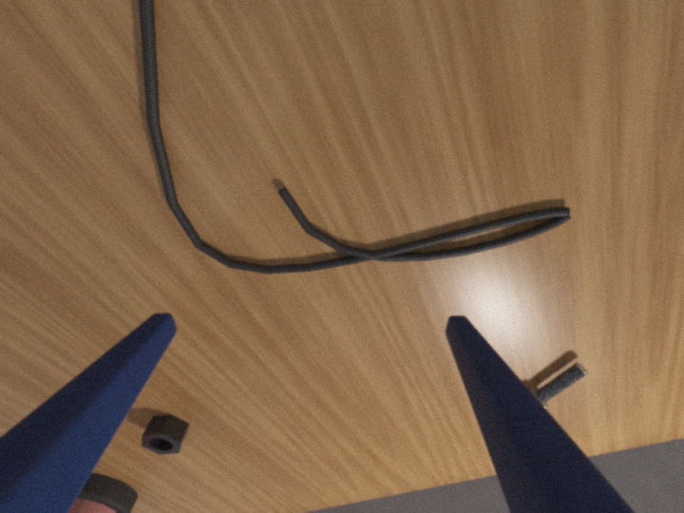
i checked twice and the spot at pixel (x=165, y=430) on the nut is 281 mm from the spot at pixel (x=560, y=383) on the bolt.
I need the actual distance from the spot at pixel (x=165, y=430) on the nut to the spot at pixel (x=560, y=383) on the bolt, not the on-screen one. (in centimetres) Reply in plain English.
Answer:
It's 28.1cm.
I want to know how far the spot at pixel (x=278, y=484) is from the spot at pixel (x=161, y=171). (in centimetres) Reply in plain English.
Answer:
Straight line: 31cm.
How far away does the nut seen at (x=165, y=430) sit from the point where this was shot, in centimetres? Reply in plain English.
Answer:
That's 22.4cm.
